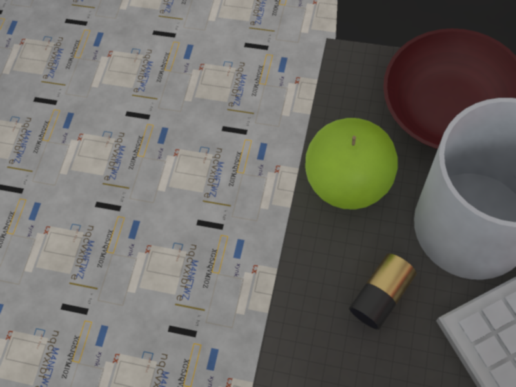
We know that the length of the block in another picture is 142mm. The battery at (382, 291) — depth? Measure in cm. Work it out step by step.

Actual size ≈ 5.4 cm
Edge pixels: (361, 321), (404, 259)
Size in pixels = √((404 - 361)² + (321 - 259)²) = 75 px
Focal length ≈ 660 px
Distance from the camera = focal length · actual size / size in pixels = 660 · 5.4 / 75 = 47.5 cm
